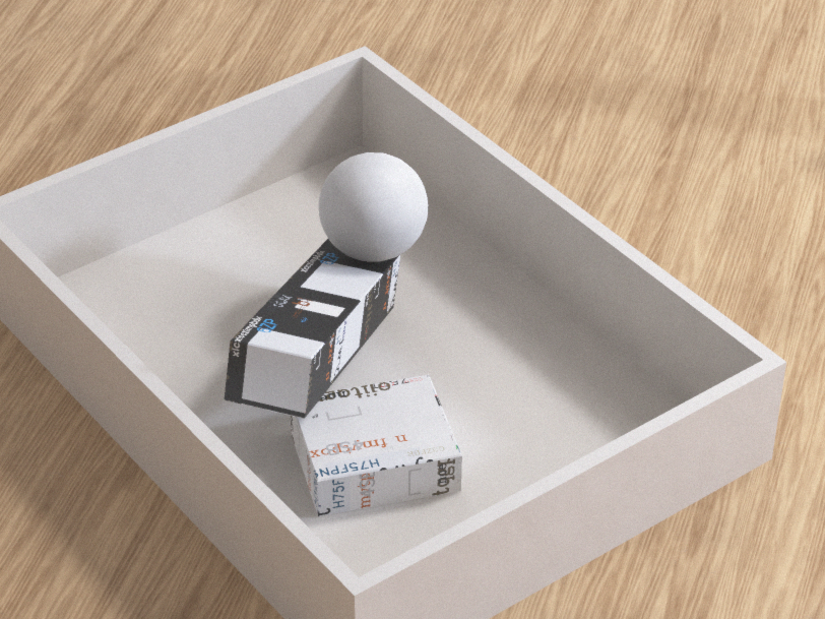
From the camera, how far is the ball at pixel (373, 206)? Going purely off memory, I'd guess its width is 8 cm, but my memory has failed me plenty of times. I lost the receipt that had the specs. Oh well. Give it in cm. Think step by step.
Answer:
Actual size ~ 6.5 cm
Edge pixels: (319, 207), (427, 207)
Size in the image = 427 - 319 = 108 px
Focal length ~ 2300 px
Depth = focal length * actual size / size in the image = 2300 * 6.5 / 108 = 138.4 cm
